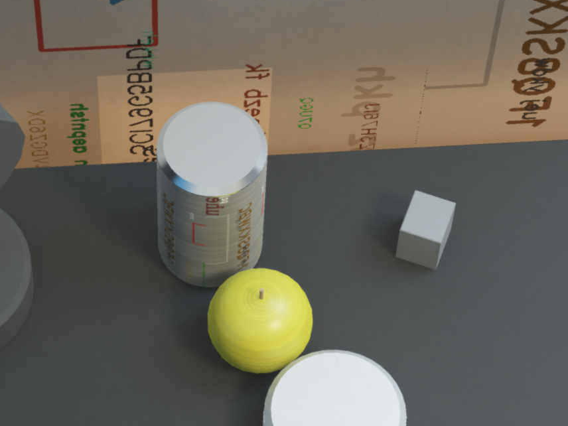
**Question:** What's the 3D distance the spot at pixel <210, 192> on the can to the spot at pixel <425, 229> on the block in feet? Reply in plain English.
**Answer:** About 0.5 feet apart.

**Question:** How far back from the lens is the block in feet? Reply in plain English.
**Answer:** The depth is 4.9 feet.

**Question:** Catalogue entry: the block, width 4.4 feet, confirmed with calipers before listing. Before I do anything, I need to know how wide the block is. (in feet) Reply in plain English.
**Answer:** About 0.1 feet, going by the photo. Is 4.4 feet a typo?

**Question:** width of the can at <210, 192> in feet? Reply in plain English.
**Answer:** It's about 0.2 feet across.

